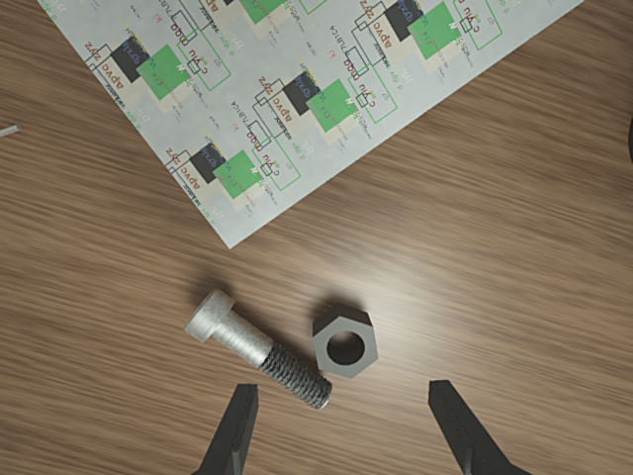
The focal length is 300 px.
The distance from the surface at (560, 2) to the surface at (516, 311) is 7.3 in.
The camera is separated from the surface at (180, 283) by 7.9 in.
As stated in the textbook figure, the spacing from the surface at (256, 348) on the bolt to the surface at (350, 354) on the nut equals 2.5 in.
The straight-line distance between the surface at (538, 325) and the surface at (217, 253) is 9 in.
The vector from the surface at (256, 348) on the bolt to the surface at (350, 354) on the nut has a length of 2.5 in.
